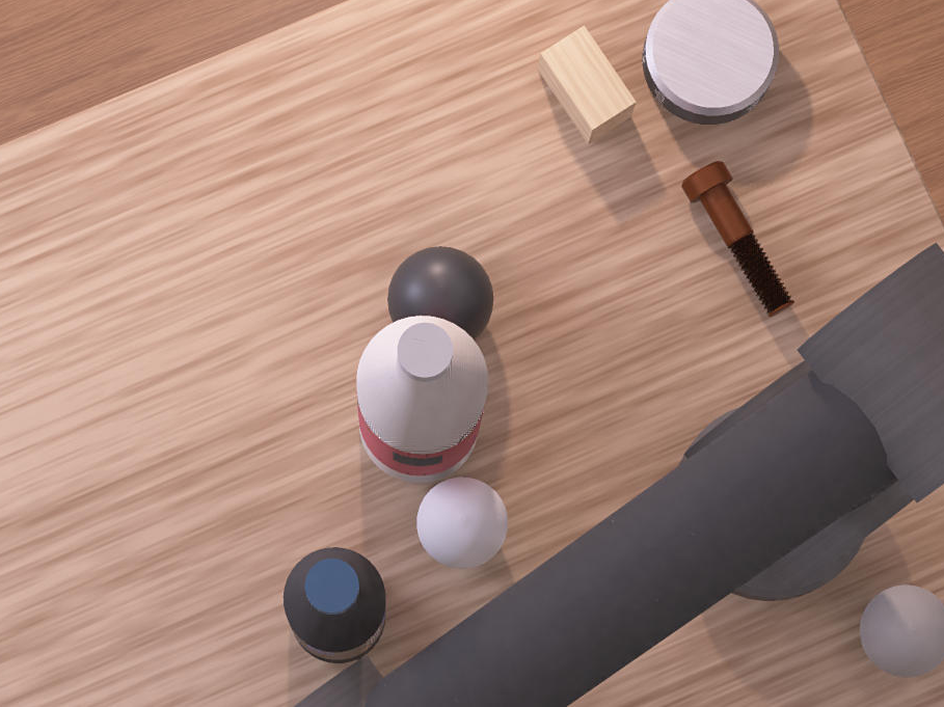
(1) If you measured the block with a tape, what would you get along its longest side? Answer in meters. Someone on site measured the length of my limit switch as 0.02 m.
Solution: 0.06 m
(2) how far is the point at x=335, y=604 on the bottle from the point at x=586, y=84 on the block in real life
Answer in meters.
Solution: 0.42 m
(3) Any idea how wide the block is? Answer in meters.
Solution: 0.04 m
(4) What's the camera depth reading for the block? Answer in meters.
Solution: 1.99 m
